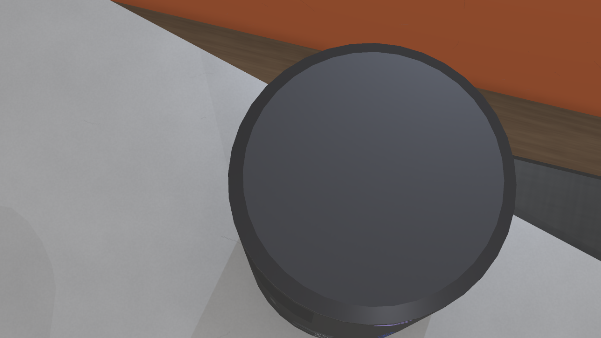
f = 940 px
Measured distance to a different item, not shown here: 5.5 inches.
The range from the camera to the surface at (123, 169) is 13.8 inches.
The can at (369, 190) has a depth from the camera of 9.3 inches.
